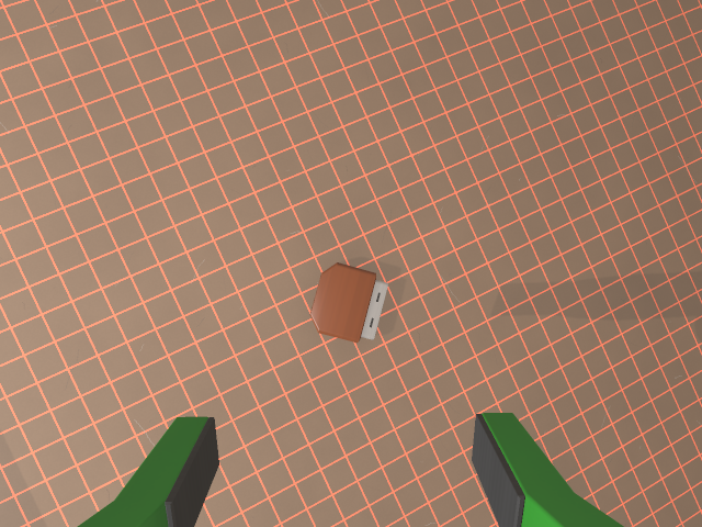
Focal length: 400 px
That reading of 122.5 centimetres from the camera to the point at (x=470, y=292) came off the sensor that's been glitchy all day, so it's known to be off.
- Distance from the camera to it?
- 22 centimetres
